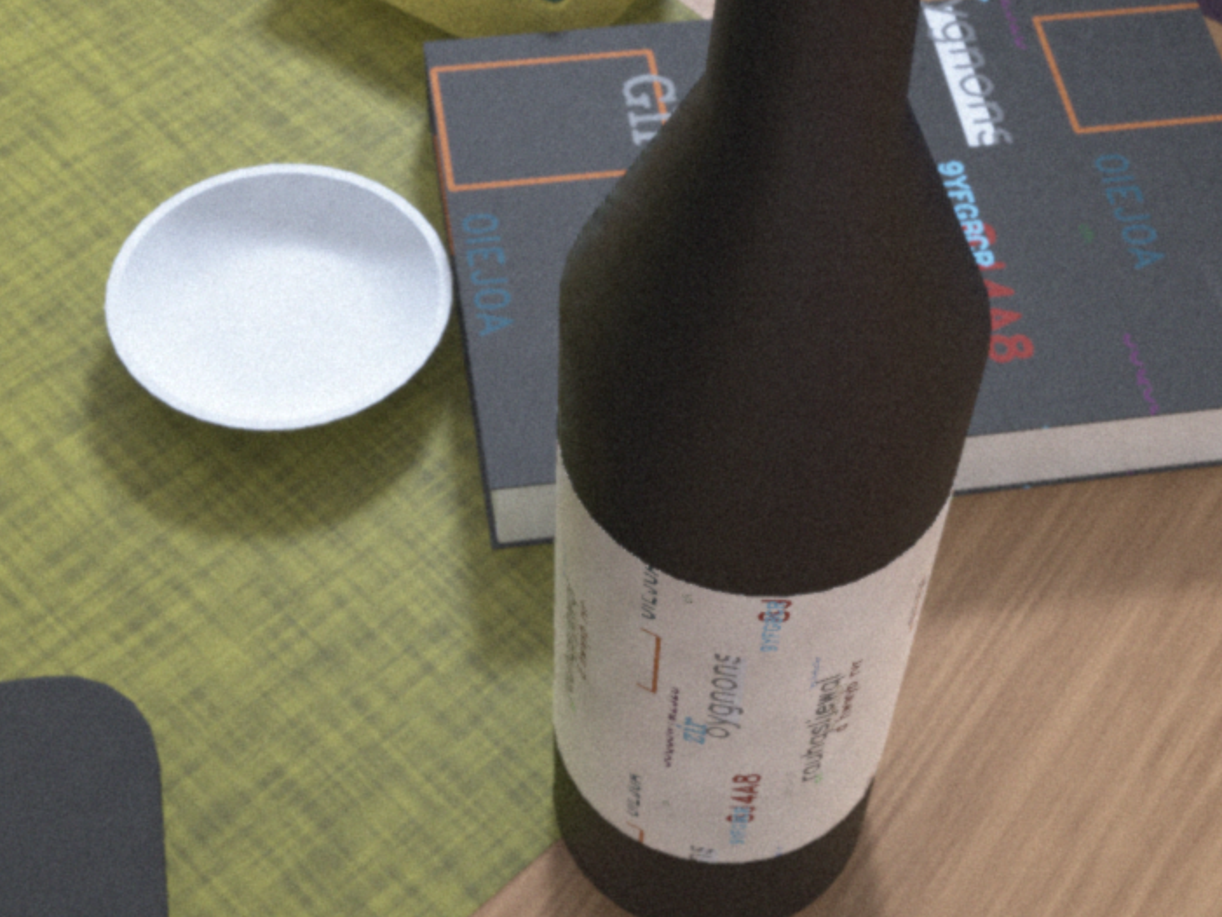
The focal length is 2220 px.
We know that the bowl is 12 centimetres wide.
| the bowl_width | 12 centimetres |
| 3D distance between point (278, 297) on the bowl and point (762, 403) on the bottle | 37.8 centimetres |
